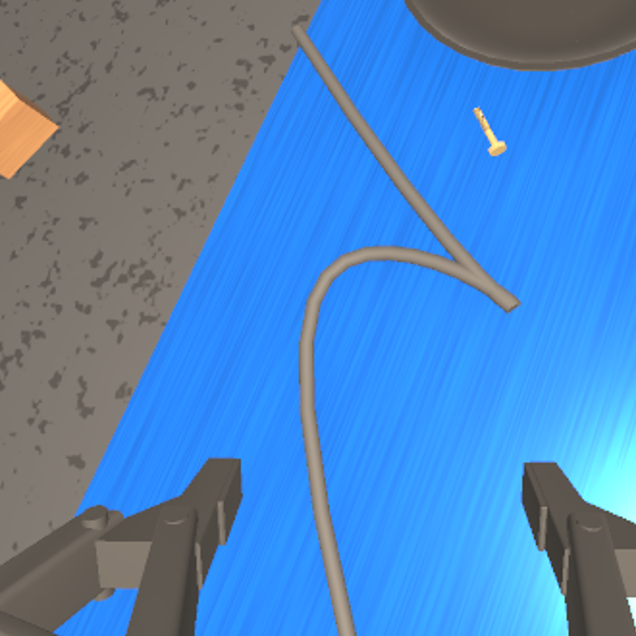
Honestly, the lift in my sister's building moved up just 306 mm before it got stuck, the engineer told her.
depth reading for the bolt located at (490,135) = 248 mm.
